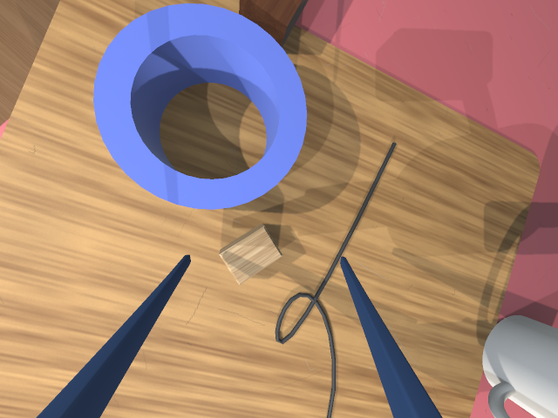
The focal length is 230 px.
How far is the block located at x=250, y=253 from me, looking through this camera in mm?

156 mm.

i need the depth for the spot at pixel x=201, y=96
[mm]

168 mm.

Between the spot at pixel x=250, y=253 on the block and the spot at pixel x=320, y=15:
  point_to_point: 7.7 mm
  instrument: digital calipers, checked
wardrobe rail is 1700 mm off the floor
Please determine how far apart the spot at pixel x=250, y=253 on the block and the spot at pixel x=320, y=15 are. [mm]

It looks closer to 197 mm, so I'd double-check that 7.7 mm.

